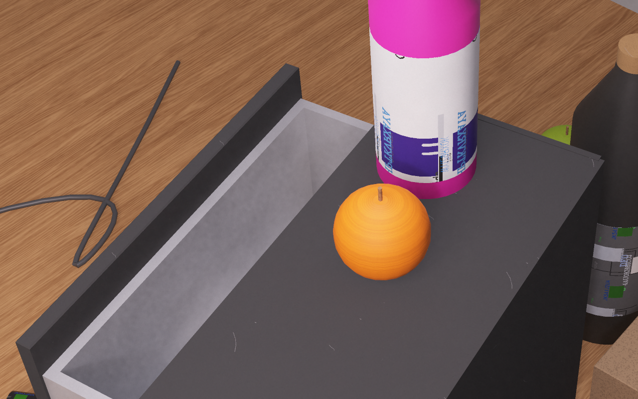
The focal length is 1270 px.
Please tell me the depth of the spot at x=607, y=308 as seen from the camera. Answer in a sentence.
I'd say 112.3 centimeters.
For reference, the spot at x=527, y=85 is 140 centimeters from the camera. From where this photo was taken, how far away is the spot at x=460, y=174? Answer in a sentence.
The camera is 82.1 centimeters from the spot at x=460, y=174.
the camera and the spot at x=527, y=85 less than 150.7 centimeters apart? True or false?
true
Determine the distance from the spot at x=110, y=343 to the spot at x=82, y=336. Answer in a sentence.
I get 2.6 centimeters.
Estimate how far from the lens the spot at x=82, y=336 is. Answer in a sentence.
The camera is 81.3 centimeters from the spot at x=82, y=336.
